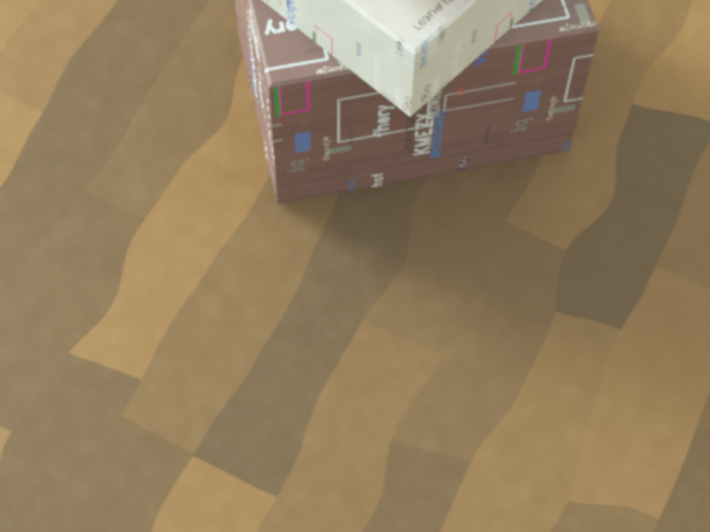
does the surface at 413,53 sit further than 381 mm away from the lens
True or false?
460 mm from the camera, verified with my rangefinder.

True.

